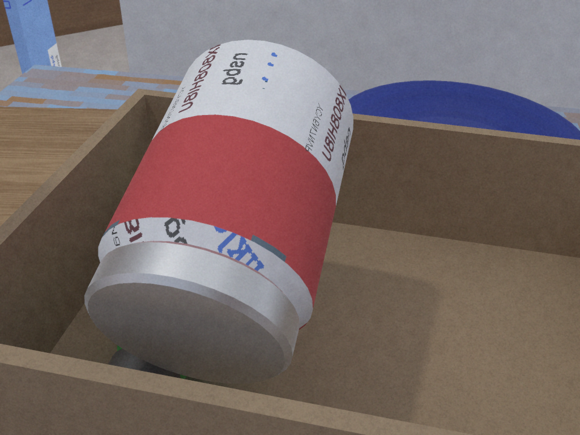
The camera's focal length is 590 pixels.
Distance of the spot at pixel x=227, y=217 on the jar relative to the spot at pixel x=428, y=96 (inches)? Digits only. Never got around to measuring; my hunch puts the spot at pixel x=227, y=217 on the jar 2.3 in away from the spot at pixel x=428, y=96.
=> 14.3
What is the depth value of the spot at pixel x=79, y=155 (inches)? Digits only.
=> 11.3
